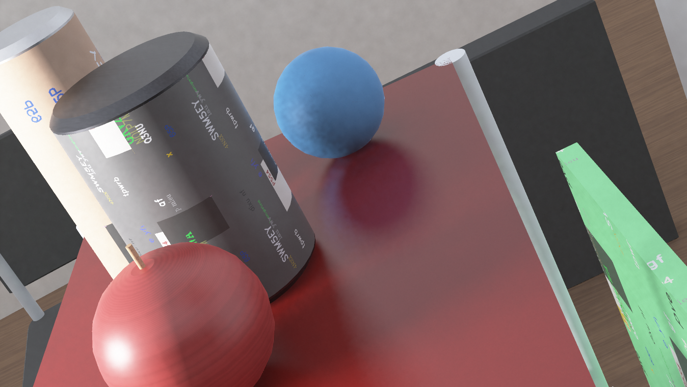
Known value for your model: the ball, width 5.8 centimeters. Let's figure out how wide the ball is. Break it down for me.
Real size = 5.8 cm (given)
Answer: 5.8 cm
